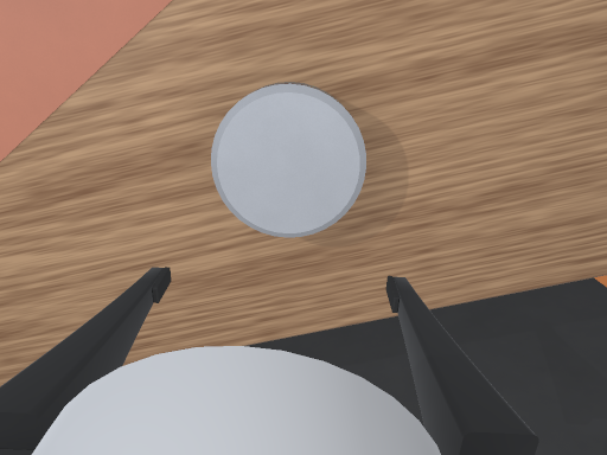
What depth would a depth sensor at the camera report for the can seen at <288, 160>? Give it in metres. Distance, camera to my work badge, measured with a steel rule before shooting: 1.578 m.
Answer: That's 0.242 m.
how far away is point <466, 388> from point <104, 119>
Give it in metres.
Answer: Straight line: 0.248 m.
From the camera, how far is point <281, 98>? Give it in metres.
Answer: 0.231 m from the camera.
